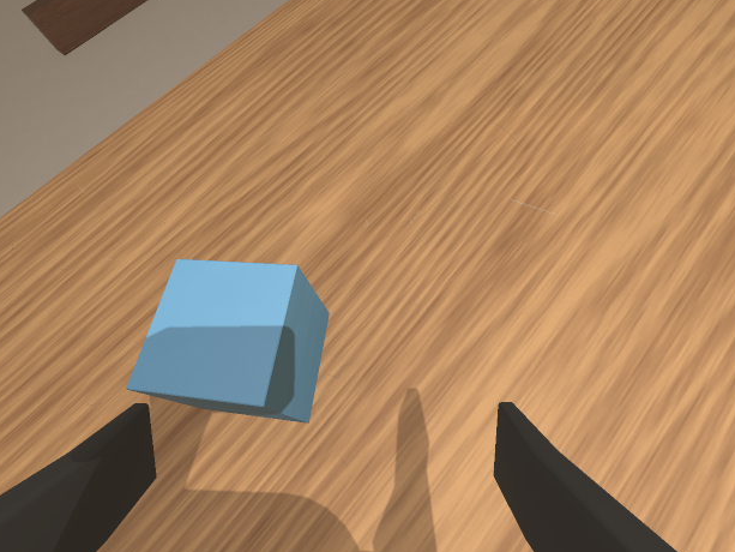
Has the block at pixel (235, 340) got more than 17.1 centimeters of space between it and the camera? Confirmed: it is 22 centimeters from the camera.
yes
